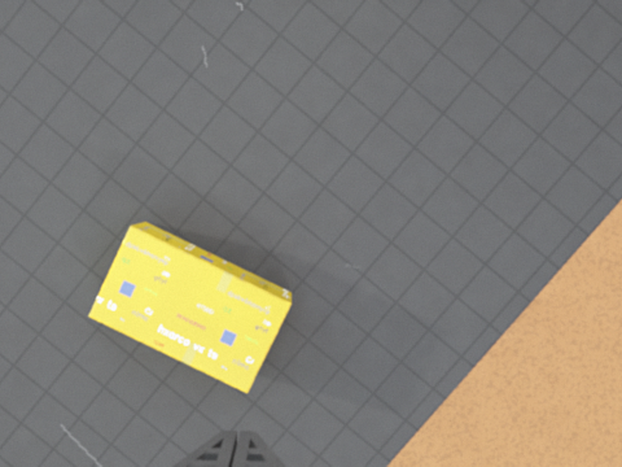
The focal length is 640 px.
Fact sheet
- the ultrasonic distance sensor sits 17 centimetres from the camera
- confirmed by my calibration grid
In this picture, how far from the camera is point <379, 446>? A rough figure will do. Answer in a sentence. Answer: Point <379, 446> has a depth from the camera of 33 centimetres.
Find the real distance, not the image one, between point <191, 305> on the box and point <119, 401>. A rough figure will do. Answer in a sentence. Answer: From point <191, 305> on the box to point <119, 401> it is 8 centimetres.
